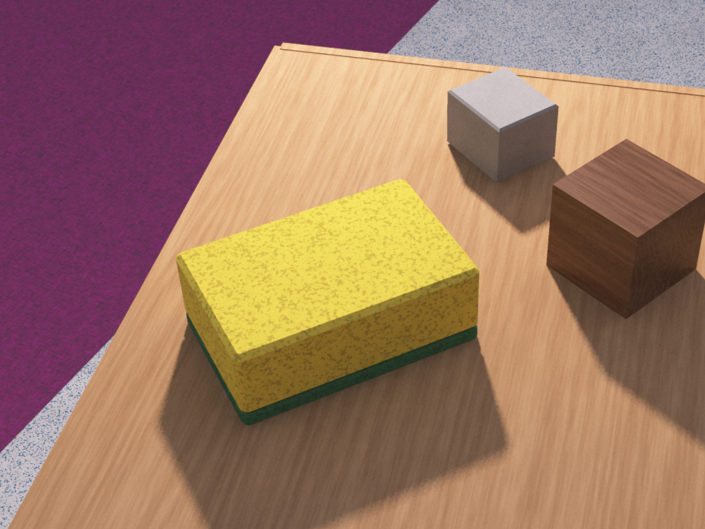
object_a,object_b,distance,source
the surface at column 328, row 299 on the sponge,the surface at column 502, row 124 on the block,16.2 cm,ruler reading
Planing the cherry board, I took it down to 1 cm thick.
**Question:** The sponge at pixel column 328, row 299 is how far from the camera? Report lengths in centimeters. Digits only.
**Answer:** 55.8

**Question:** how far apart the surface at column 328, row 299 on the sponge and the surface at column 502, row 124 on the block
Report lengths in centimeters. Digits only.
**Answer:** 16.2

